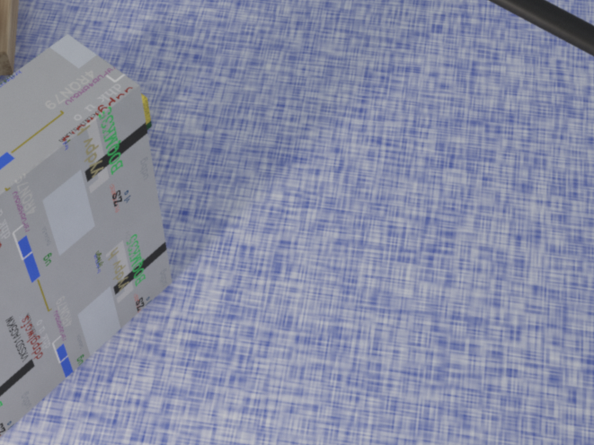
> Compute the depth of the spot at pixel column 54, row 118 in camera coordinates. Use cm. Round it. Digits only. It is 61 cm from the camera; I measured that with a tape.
61
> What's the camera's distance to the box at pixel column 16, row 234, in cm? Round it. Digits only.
61
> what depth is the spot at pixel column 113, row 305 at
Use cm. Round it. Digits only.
75
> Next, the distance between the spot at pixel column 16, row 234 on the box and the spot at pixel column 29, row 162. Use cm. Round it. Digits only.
5
